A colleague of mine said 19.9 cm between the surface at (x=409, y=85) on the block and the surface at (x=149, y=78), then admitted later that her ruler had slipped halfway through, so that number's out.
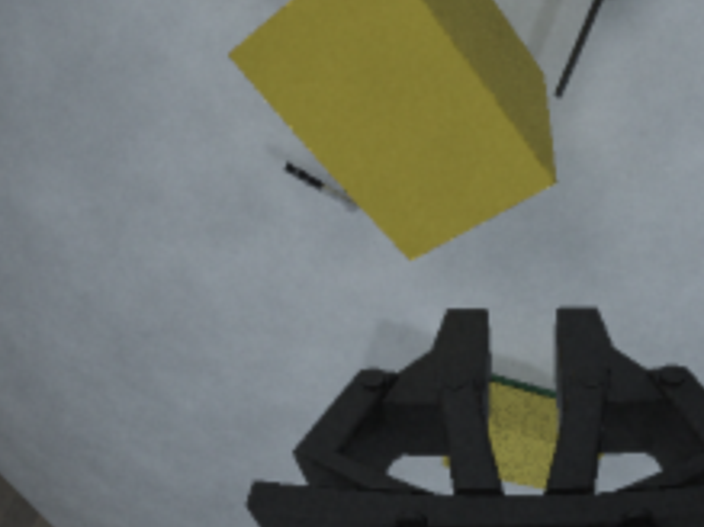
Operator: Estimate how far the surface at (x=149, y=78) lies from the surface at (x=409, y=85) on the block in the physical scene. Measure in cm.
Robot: 17.1 cm
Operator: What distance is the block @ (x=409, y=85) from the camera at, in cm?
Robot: 16.3 cm
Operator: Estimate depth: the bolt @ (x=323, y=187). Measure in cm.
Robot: 29 cm
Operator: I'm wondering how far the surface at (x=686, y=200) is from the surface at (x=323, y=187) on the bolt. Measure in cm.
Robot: 17.3 cm
